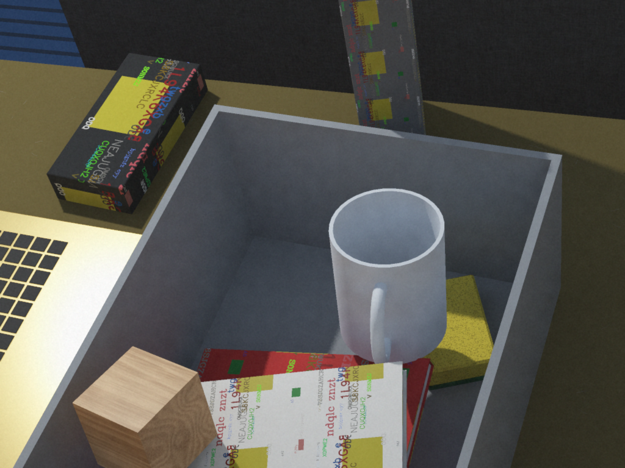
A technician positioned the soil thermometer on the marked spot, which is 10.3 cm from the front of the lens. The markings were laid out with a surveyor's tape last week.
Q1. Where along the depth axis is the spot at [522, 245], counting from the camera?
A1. 102.8 cm

